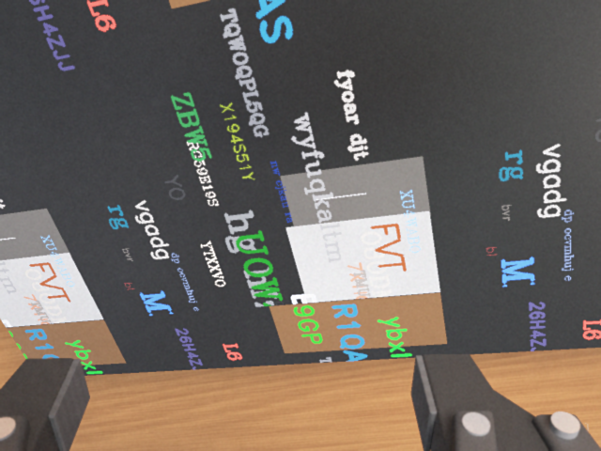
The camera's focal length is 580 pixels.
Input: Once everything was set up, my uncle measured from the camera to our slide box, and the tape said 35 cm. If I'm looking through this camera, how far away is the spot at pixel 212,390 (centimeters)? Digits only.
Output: 26
